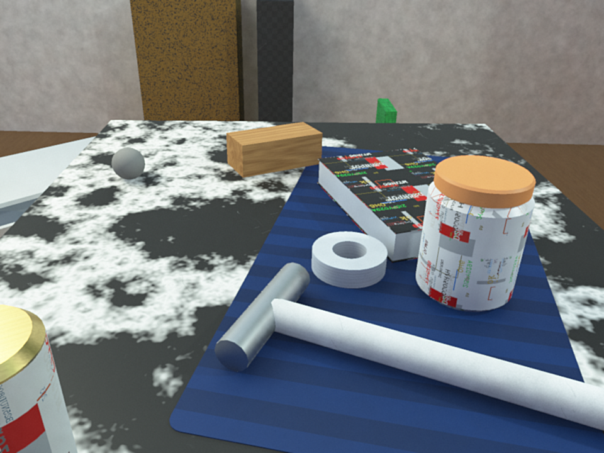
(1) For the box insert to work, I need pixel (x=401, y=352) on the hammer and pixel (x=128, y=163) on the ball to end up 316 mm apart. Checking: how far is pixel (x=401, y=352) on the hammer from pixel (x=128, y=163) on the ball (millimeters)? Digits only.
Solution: 426
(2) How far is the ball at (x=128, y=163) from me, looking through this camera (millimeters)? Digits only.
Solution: 645
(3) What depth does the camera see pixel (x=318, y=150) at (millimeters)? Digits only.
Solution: 717
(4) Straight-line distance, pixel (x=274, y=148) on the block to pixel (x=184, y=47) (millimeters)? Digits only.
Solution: 2094
